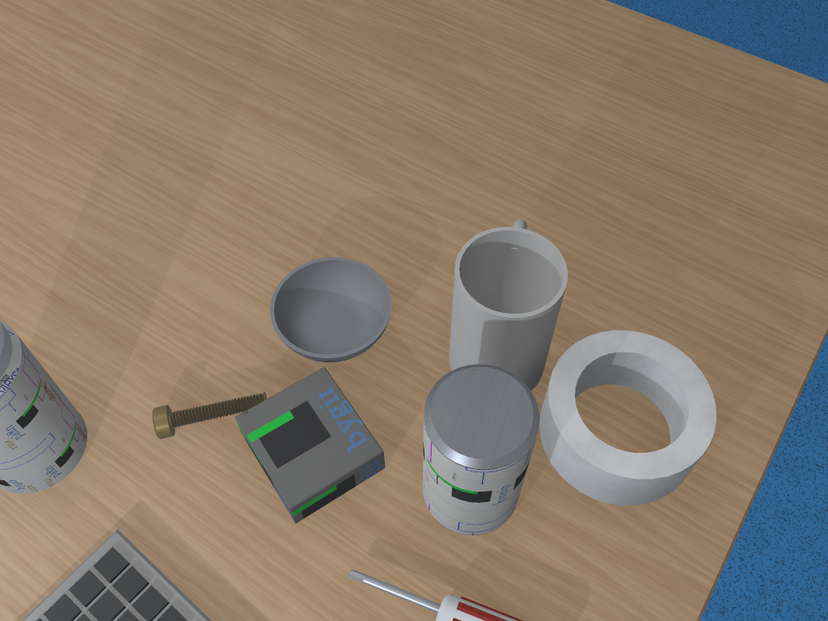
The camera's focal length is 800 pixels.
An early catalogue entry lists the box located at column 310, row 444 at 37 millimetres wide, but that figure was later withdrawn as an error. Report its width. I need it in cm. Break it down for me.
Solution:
Depth ≈ 54.4 cm
Opposite edges: (264, 471), (357, 414)
Apparent span = √((357 − 264)² + (471 − 414)²) = 109 px
Physical span = depth × apparent span / focal length = 54.4 × 109 / 800 = 7.4 cm
